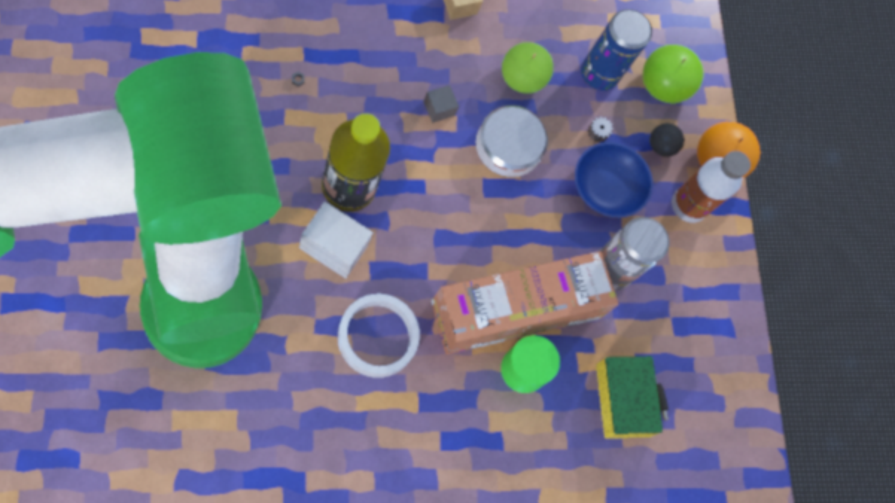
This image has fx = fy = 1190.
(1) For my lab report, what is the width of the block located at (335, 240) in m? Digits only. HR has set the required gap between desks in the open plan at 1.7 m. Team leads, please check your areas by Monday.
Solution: 0.07
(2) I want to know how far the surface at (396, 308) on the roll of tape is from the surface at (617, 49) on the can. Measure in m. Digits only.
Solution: 0.41
